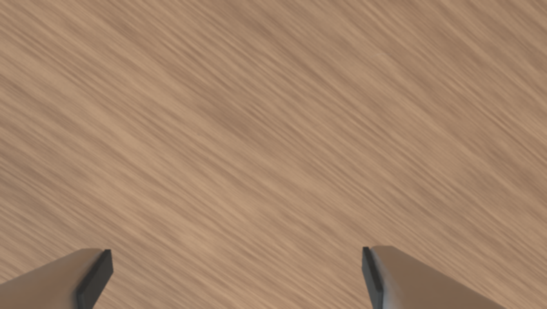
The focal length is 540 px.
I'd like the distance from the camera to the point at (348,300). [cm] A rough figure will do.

About 23 centimetres.

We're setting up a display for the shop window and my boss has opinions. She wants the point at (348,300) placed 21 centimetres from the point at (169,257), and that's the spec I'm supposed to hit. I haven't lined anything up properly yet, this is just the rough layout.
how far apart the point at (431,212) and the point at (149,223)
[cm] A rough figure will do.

About 11 centimetres.

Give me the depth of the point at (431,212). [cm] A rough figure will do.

About 20 centimetres.

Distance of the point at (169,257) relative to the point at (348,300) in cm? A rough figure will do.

About 8 centimetres.

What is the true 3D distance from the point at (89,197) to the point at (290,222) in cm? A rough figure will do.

About 8 centimetres.

